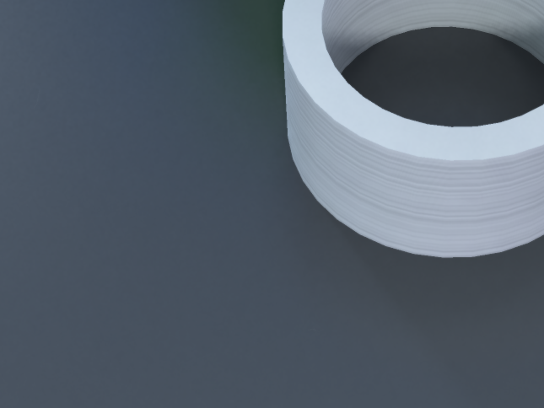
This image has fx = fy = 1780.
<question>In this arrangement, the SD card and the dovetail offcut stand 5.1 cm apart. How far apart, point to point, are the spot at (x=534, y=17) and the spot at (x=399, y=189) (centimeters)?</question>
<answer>Approx. 8.6 centimeters</answer>
